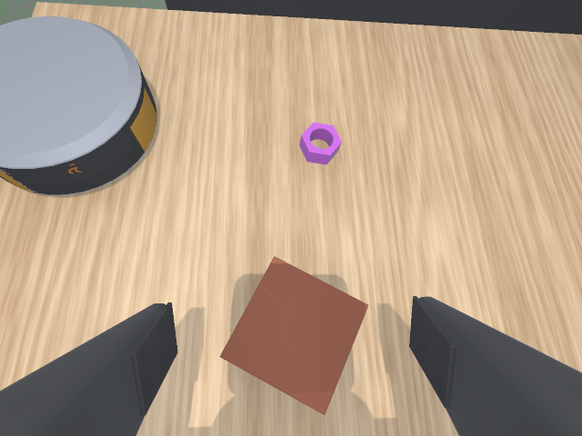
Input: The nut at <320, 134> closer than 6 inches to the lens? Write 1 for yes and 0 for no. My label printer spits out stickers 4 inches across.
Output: 0
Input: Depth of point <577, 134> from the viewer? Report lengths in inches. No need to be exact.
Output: 8 inches
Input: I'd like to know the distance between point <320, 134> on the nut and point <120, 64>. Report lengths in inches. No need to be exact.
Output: 4 inches
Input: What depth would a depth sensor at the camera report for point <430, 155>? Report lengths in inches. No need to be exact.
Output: 8 inches
